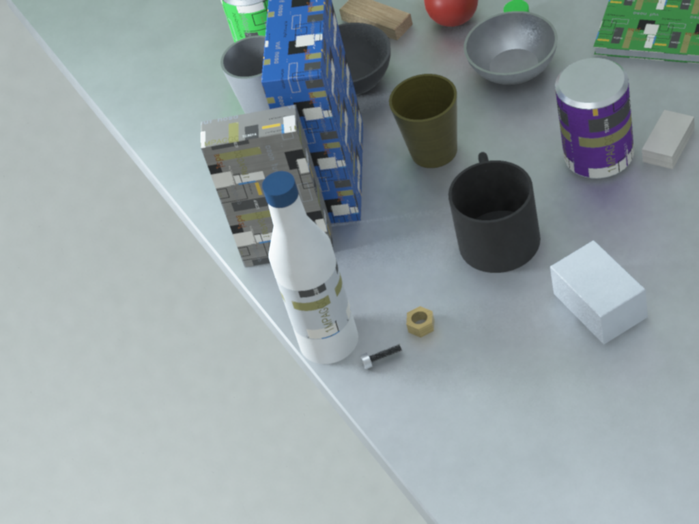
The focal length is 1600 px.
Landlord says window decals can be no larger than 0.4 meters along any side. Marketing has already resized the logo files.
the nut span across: 0.03 meters
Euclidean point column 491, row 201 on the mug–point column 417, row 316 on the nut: 0.16 meters
